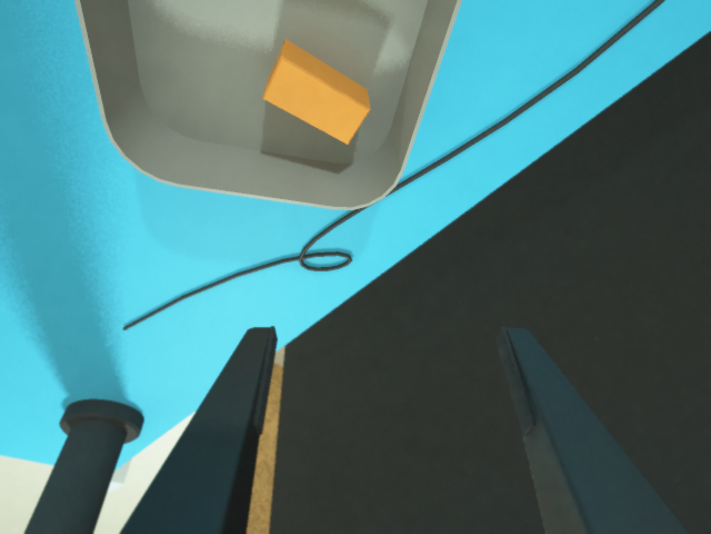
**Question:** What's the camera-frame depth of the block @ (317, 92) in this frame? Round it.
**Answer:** ~8in

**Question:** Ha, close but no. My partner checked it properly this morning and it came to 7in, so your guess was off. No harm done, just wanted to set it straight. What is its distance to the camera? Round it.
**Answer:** 7in

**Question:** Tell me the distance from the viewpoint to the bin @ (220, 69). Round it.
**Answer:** ~8in

